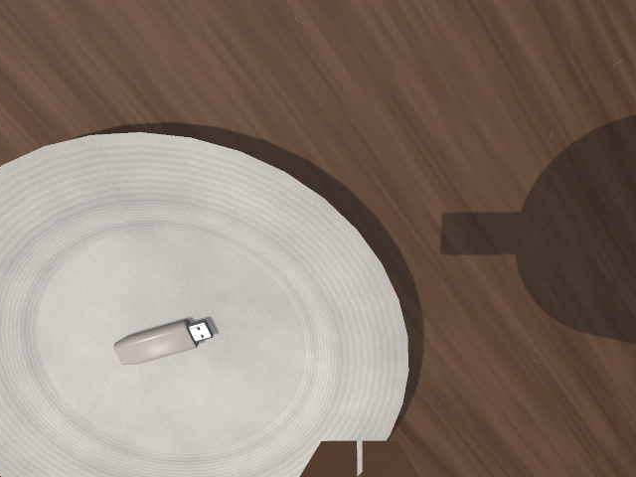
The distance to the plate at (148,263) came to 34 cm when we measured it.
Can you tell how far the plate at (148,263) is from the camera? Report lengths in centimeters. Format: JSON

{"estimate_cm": 34}

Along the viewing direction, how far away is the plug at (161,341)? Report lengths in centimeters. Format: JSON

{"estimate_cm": 35}

